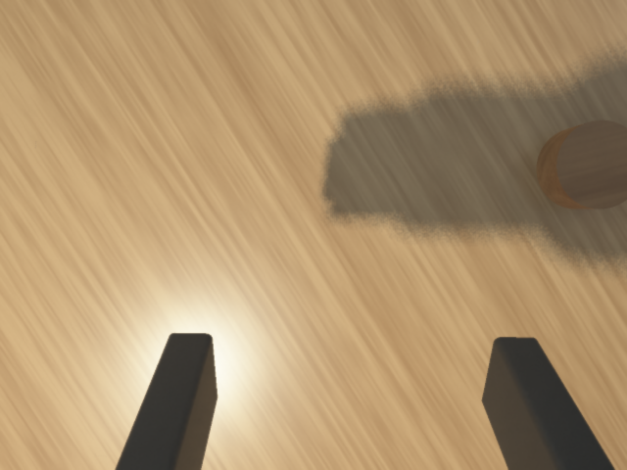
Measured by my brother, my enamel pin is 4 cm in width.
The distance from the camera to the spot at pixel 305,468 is 26 cm.
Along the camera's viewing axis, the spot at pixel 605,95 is 25.2 cm out.
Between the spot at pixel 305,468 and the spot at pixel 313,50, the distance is 20.2 cm.
